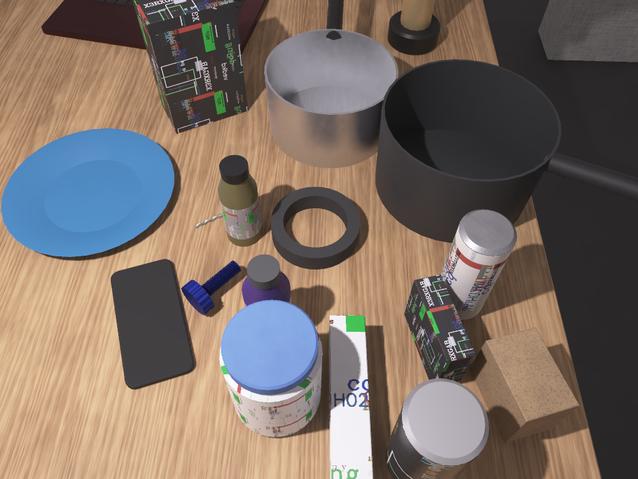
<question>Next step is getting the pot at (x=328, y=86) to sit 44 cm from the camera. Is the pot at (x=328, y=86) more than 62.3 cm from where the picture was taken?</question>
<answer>Yes</answer>
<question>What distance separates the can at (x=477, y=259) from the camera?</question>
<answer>It's about 50.3 cm away.</answer>
